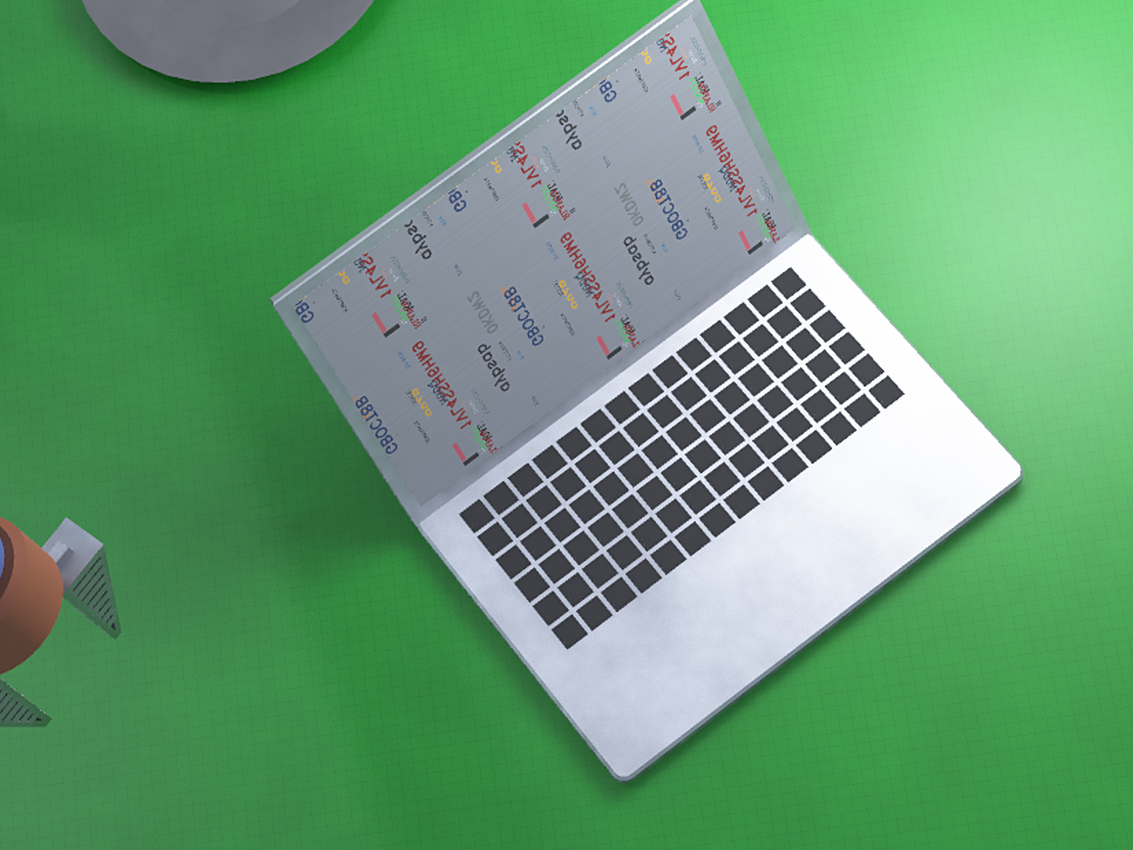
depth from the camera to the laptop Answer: 5.7 ft
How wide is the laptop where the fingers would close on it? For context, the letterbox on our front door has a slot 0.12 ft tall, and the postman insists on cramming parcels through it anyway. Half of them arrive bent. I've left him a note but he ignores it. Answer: 1 ft
